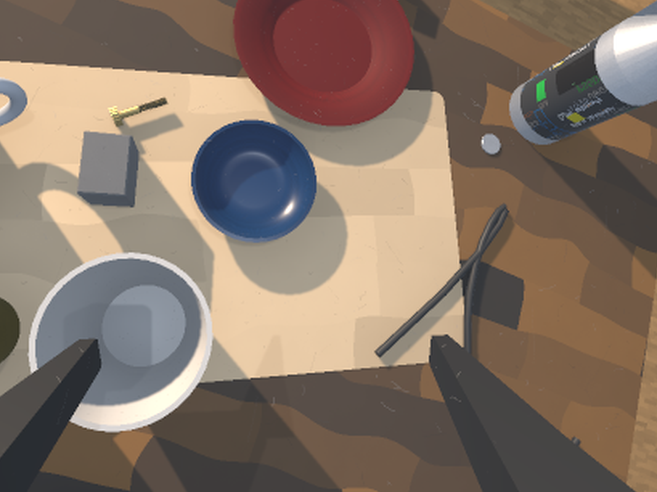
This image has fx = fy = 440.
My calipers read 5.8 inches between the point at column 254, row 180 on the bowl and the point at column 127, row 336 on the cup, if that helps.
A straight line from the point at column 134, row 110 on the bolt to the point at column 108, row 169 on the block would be 2.6 inches long.
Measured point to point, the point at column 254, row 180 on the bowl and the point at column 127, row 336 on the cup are 5.8 inches apart.
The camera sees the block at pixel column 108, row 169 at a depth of 11.1 inches.
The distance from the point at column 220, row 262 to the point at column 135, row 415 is 5.1 inches.
